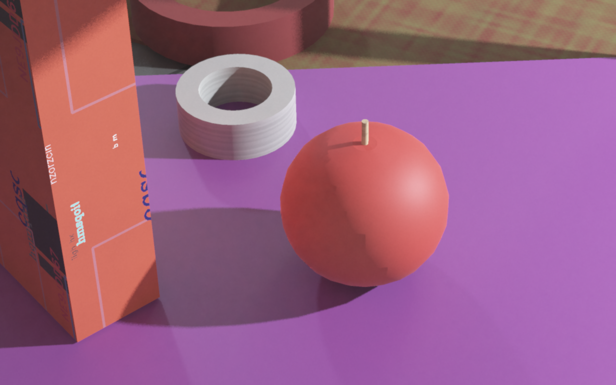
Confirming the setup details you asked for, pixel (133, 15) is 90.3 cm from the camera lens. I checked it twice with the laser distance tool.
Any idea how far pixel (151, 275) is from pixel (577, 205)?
22.1 cm
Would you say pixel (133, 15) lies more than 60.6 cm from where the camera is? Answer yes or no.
yes
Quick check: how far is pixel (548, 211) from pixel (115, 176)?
23.1 cm
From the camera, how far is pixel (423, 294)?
70.8 cm
